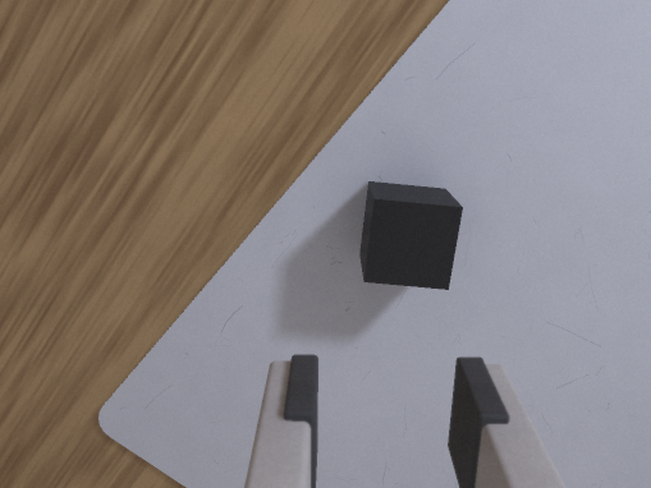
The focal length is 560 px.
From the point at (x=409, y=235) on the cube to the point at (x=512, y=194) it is 5 centimetres.
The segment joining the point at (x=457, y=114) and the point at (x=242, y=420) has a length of 15 centimetres.
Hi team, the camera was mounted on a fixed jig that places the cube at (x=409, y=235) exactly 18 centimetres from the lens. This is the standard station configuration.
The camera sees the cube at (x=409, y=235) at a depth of 18 centimetres.
